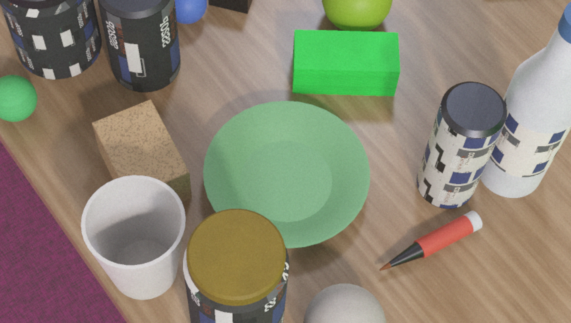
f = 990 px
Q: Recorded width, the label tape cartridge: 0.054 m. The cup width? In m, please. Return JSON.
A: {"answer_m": 0.079}
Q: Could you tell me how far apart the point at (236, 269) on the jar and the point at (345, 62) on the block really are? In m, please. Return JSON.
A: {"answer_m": 0.286}
